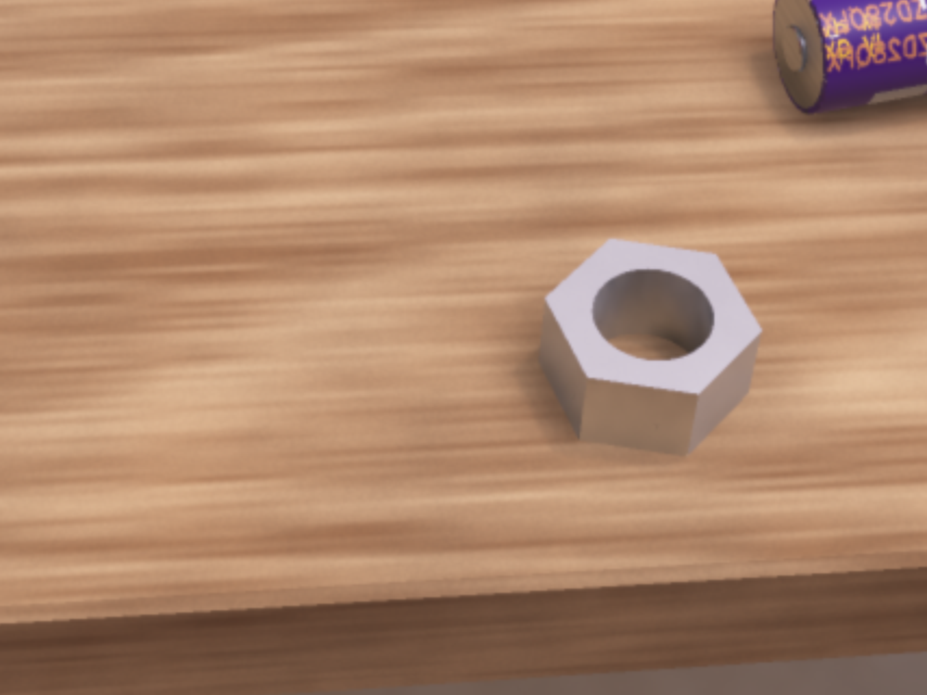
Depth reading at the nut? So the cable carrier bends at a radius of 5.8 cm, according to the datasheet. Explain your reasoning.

Actual size ≈ 3.6 cm
Edge pixels: (540, 331), (753, 363)
Size in the image = √((753 − 540)² + (363 − 331)²) = 215 px
Focal length ≈ 2280 px
Distance = focal length × actual size ÷ size in the image = 2280 × 3.6 ÷ 215 = 38.2 cm
